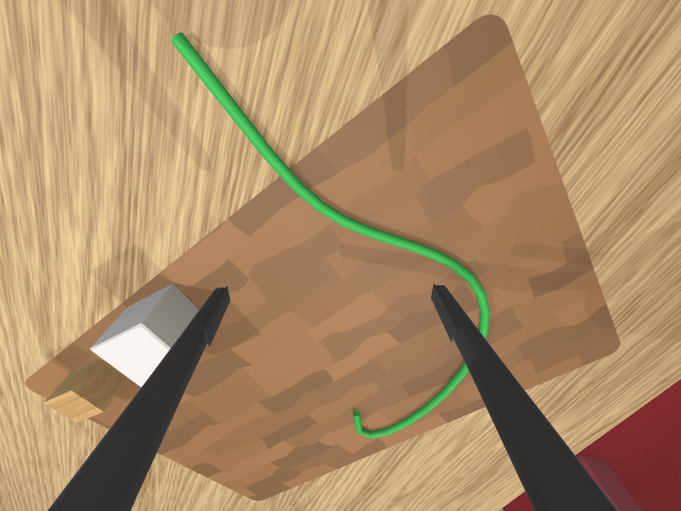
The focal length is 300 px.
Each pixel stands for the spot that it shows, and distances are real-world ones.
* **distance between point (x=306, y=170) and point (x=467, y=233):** 11 centimetres
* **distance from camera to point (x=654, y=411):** 147 centimetres
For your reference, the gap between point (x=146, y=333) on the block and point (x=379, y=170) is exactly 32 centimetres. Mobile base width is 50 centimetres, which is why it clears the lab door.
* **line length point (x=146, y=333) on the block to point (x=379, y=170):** 32 centimetres
